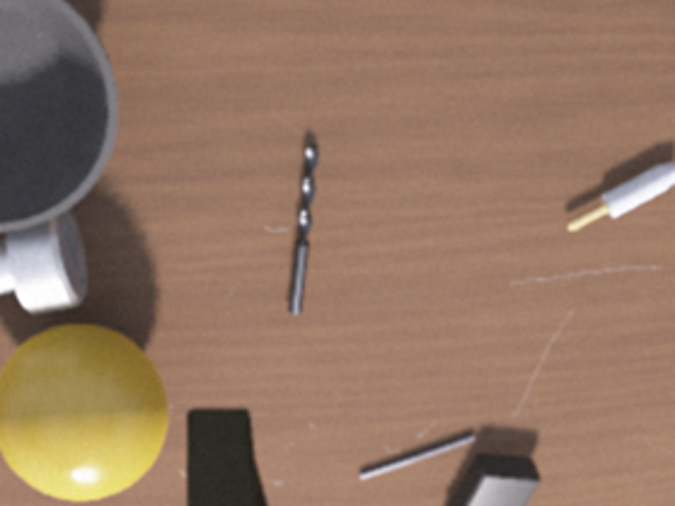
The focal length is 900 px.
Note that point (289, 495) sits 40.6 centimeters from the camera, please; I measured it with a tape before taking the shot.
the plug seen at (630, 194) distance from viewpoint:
33.7 centimeters
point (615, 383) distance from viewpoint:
39.9 centimeters
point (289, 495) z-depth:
40.6 centimeters
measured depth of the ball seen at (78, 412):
29.2 centimeters
